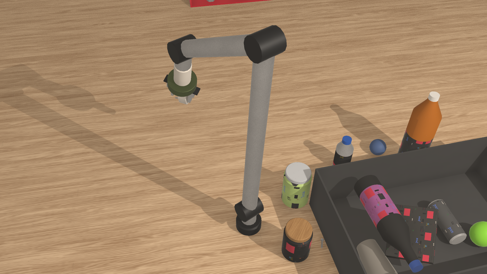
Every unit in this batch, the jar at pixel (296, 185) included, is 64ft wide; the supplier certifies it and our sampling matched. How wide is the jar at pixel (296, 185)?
64ft can't be right. It looks like about 0.3ft.
